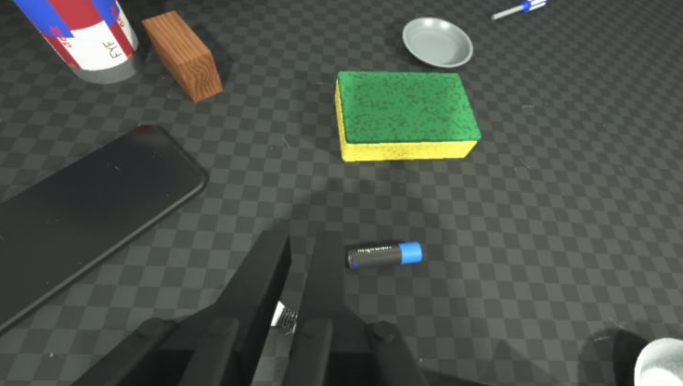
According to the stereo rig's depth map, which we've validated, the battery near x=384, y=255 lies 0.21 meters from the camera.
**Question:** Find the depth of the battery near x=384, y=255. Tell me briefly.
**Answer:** The battery near x=384, y=255 is at a depth of 0.21 meters.

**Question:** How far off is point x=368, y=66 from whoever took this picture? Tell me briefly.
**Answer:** The distance from the camera to point x=368, y=66 is 0.31 meters.

